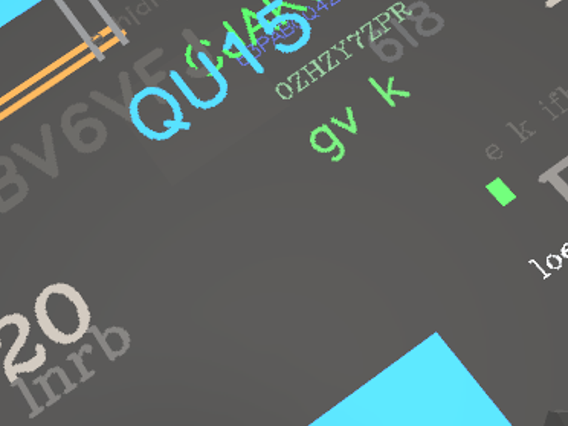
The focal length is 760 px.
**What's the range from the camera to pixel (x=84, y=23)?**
It's roughly 27.2 centimetres from the lens.

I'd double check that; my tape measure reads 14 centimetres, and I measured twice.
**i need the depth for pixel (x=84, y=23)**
14 centimetres, as you mentioned.

